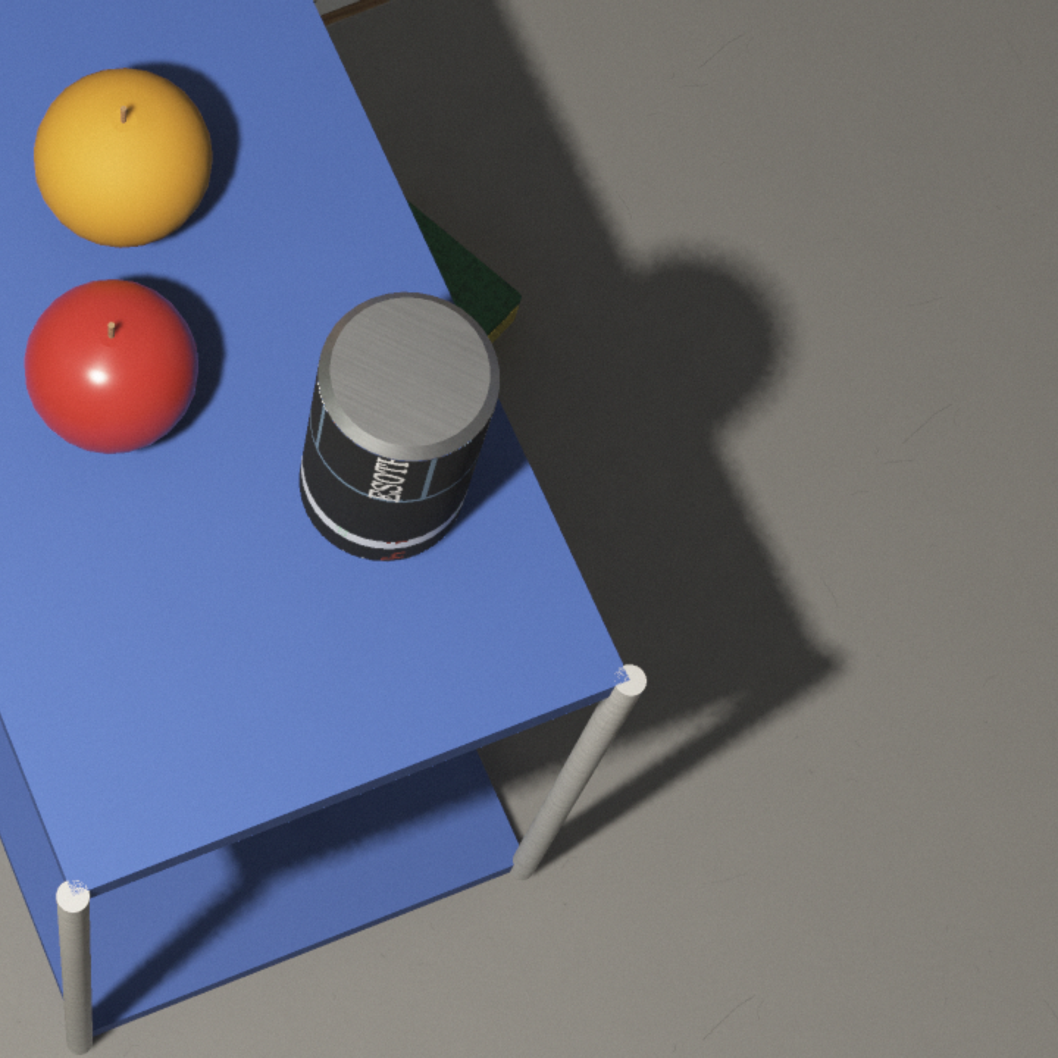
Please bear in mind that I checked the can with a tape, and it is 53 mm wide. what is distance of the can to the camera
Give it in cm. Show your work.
Physical size = 5.3 cm (your figure)
Edges: (310, 409), (482, 444)
Apparent size = sqrt((482 - 310)**2 + (444 - 409)**2) = 176 px
Focal length ~ 3050 px
Depth = focal length * physical size / apparent size = 3050 * 5.3 / 176 = 91.8 cm
